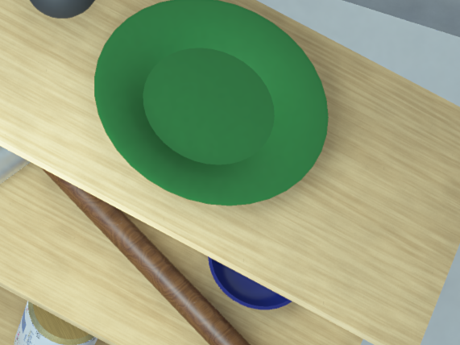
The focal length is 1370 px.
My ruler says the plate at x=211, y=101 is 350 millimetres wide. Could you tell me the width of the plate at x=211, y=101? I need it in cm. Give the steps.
Physical size ≈ 35.0 cm (given)
Answer: 35.0 cm
